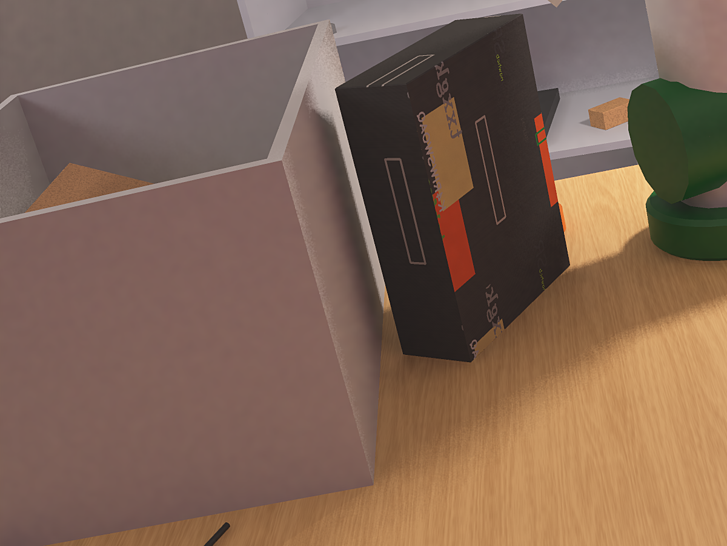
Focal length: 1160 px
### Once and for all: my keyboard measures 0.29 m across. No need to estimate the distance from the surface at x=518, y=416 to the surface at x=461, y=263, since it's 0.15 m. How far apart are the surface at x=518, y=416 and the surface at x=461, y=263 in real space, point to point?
0.15 m

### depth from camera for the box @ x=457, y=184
0.985 m

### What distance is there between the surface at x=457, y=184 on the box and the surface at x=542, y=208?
0.149 m

